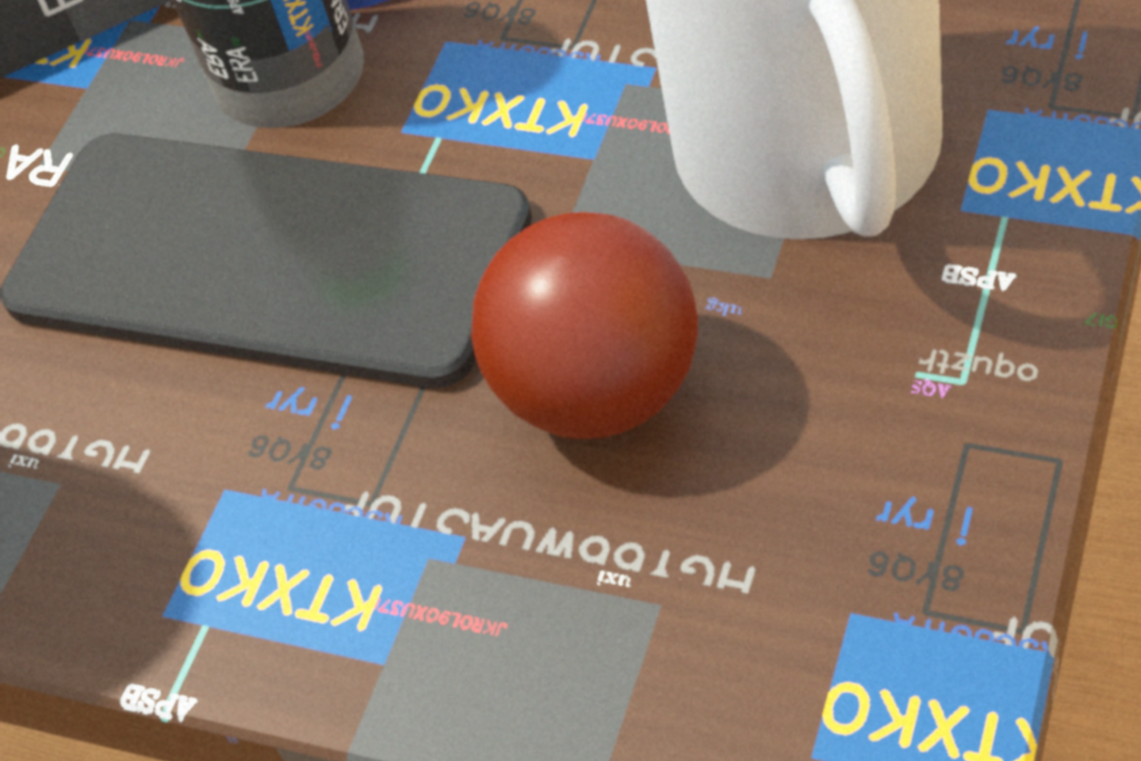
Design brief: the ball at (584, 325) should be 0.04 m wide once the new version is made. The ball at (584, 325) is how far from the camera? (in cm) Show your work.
True size ~ 5.5 cm
Edges: (473, 325), (697, 325)
Size in the image = 697 - 473 = 224 px
Focal length ~ 2060 px
Depth = focal length * true size / size in the image = 2060 * 5.5 / 224 = 50.6 cm
